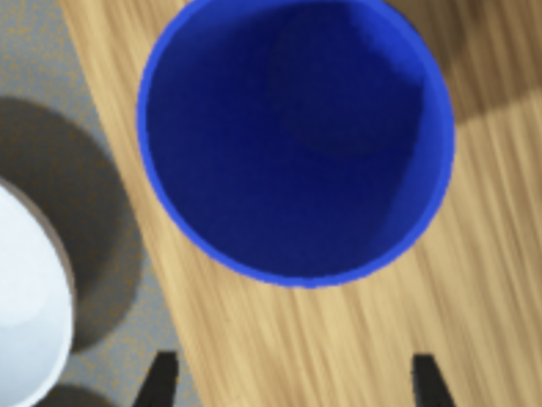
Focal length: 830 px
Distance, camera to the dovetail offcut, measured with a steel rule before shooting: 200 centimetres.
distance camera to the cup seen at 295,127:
31 centimetres
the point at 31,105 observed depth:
34 centimetres
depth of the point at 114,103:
33 centimetres
